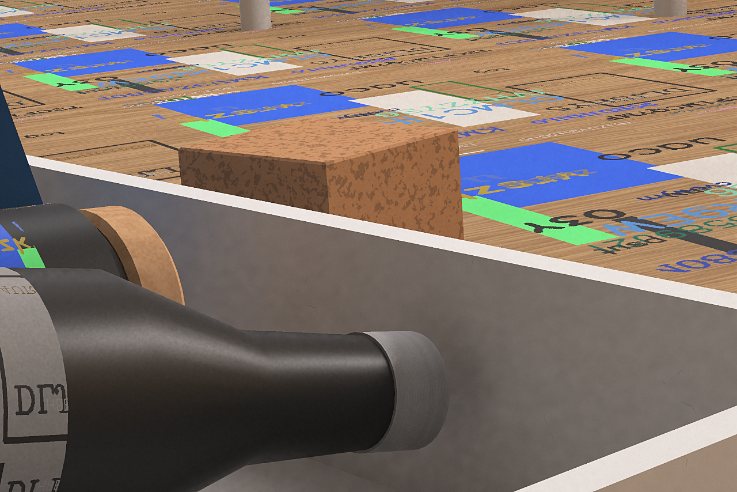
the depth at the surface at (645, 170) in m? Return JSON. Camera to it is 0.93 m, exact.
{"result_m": 0.93}
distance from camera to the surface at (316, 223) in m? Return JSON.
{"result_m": 0.512}
